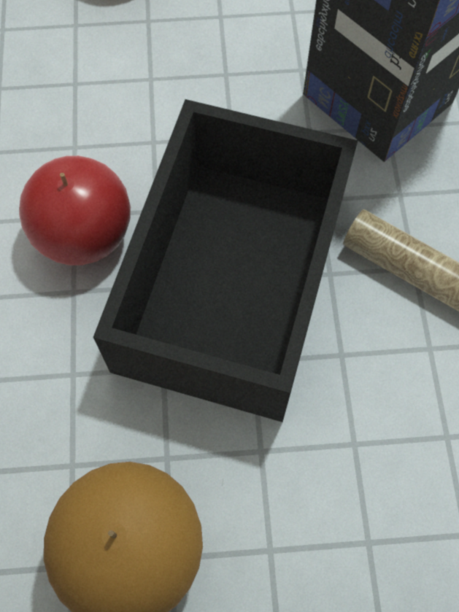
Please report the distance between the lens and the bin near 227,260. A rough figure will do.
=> It's roughly 0.47 metres from the lens.
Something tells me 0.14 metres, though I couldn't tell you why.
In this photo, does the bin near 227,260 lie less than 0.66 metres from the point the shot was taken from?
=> yes
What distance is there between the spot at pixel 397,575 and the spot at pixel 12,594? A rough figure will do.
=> Straight line: 0.2 metres.
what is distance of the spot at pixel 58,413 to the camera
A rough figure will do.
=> It's roughly 0.43 metres from the lens.
